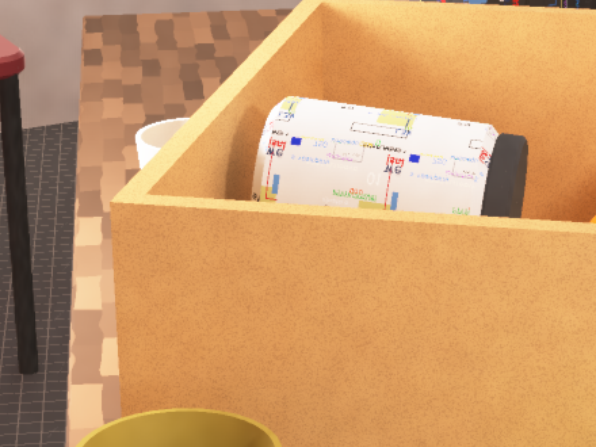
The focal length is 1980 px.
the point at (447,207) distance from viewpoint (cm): 101
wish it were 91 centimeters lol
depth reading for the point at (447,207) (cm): 101
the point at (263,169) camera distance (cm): 103
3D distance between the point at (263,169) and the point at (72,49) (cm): 287
